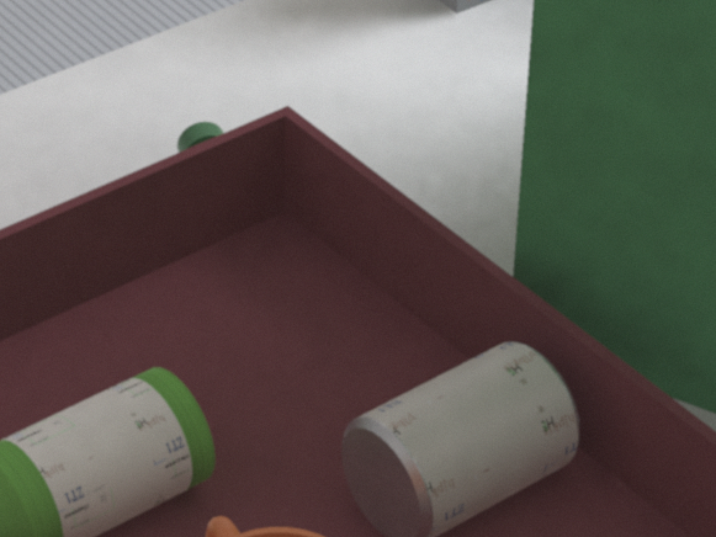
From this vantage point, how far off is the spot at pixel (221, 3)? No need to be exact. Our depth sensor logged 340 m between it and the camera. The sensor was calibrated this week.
340 m can't be right. It looks like about 337 cm.
